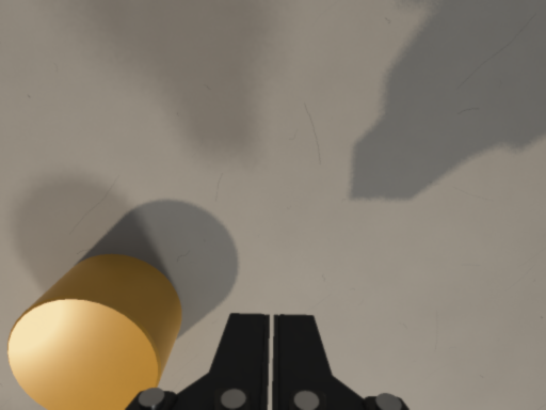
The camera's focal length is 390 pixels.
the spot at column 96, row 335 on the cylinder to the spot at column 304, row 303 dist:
8 cm.
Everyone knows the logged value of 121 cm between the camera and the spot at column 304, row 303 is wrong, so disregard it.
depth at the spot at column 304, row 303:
16 cm.
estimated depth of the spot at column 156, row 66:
13 cm.
